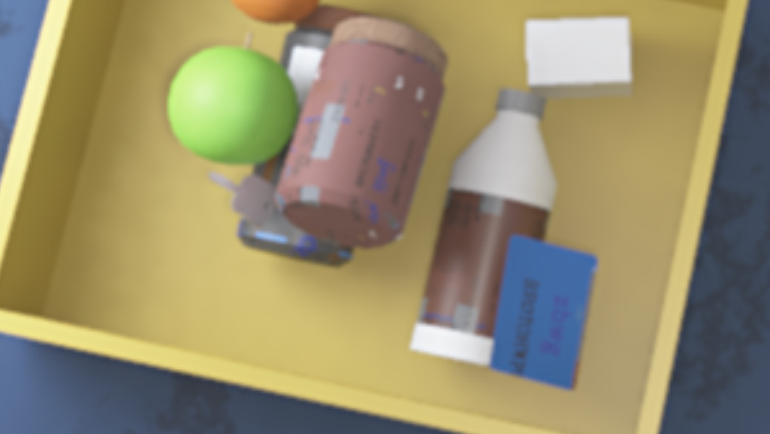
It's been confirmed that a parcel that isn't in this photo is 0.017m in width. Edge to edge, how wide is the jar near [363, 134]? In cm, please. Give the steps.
Distance from the camera ≈ 131.0 cm
Edge pixels: (305, 112), (424, 151)
Size in pixels = √((424 - 305)² + (151 - 112)²) = 125 px
Focal length ≈ 2290 px
Actual size = distance from the camera × size in pixels / focal length = 131.0 × 125 / 2290 = 7.2 cm
